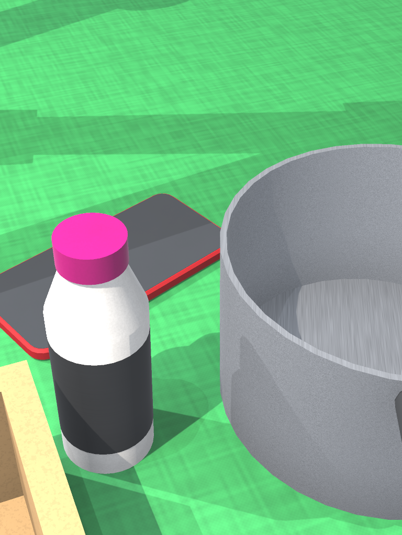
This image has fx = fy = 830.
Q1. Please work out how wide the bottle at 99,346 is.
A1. Roughly 4.4 cm

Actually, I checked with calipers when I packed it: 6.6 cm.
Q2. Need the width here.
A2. 6.6 cm

